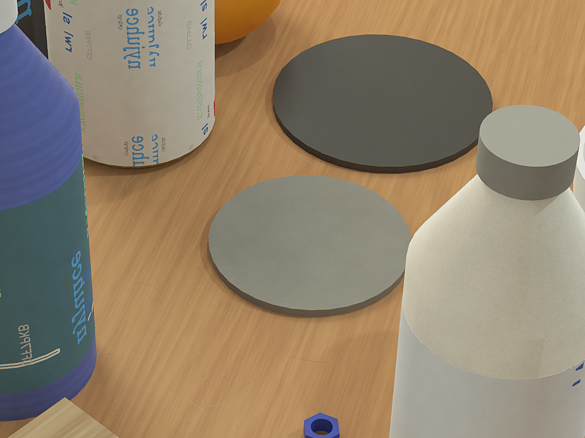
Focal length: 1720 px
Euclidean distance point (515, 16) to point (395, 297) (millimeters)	220
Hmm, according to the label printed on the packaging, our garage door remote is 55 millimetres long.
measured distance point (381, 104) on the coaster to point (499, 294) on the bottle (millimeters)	296
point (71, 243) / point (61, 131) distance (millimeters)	50
